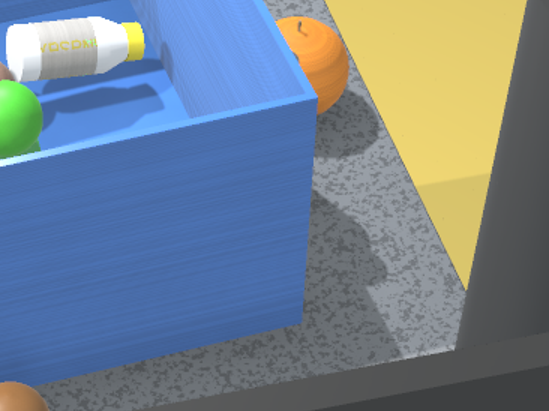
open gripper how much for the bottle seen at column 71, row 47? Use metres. 0.04 m
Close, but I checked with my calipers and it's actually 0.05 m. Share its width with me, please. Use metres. 0.05 m
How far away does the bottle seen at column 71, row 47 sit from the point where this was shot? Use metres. 2.37 m
